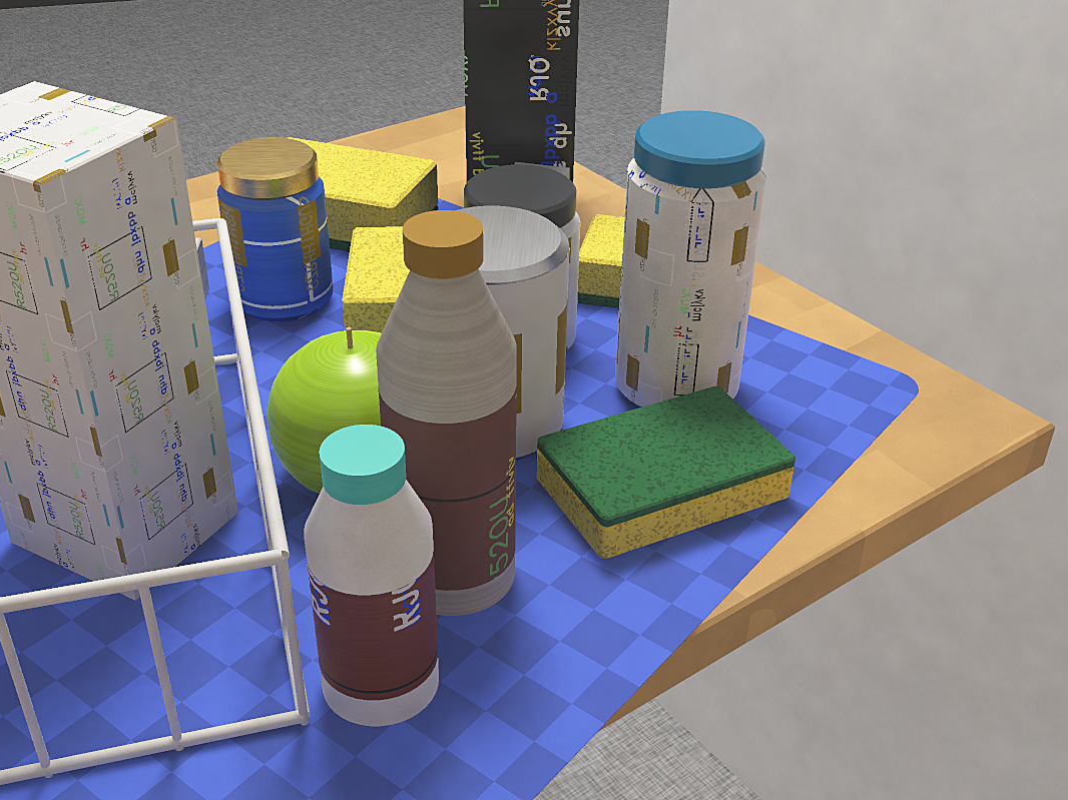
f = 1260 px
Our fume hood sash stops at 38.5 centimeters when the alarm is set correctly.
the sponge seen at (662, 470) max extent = 11 centimeters.
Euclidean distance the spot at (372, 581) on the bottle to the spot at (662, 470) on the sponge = 18.4 centimeters.
